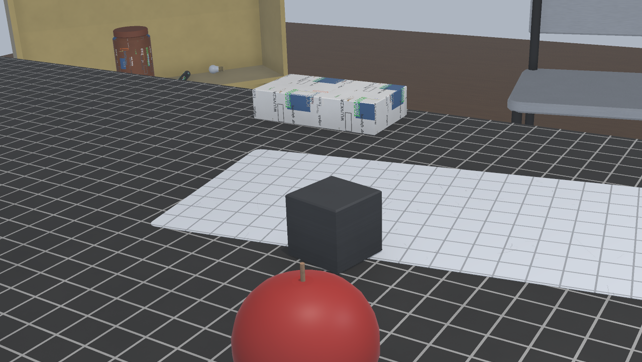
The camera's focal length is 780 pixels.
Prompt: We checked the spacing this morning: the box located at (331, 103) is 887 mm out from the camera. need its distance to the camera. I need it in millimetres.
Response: It's 887 mm away.

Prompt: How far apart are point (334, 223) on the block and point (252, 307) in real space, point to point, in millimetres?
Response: It comes to 162 mm.

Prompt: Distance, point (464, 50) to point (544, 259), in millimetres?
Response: 4539 mm

